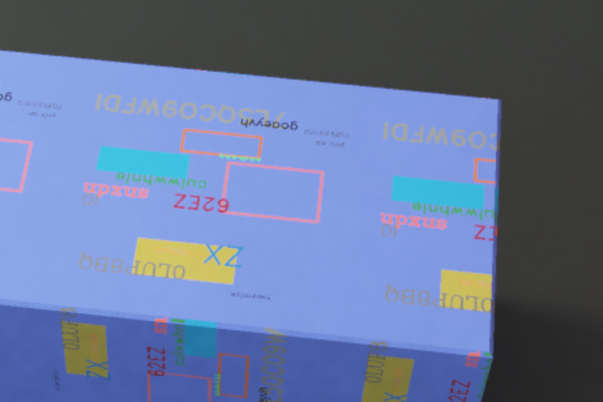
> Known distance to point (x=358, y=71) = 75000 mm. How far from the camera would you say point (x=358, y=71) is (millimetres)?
That 75000 mm doesn't fit this picture. I'd estimate 473 mm.
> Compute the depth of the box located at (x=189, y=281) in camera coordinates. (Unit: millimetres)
Around 345 mm.
